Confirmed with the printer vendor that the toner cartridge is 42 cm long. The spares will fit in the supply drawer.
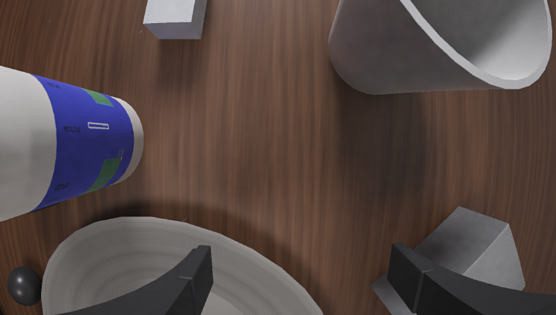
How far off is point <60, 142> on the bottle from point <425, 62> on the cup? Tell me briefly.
Going straight from point <425, 62> on the cup to point <60, 142> on the bottle covers 13 cm.
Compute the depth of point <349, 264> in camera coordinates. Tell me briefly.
Along the camera's viewing axis, point <349, 264> is 17.9 cm out.
